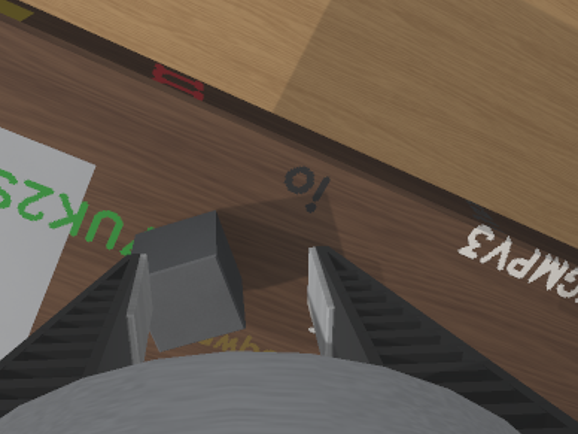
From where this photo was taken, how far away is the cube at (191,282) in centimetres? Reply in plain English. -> About 20 centimetres from the camera.
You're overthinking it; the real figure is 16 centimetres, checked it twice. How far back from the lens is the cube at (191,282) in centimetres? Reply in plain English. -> According to the information above, 16 centimetres.
